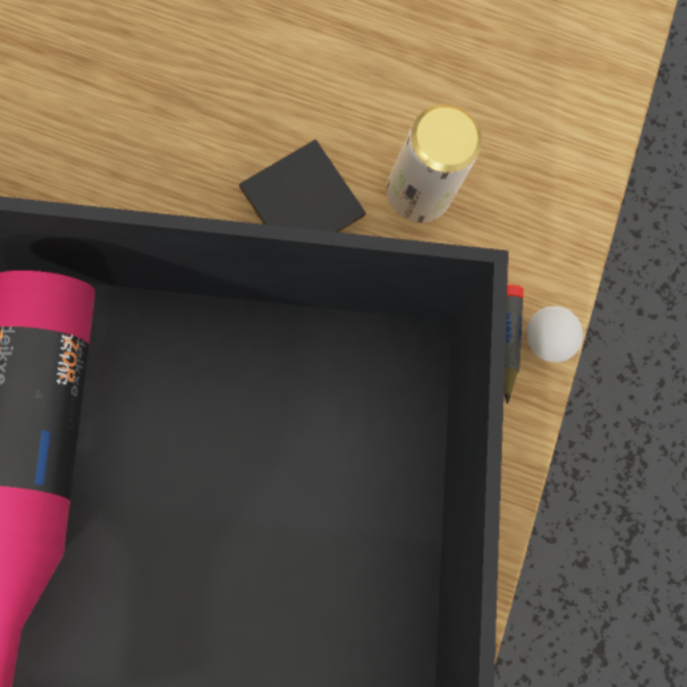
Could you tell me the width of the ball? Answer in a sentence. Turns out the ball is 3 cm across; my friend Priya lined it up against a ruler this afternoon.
I'll go with the given 3 cm.
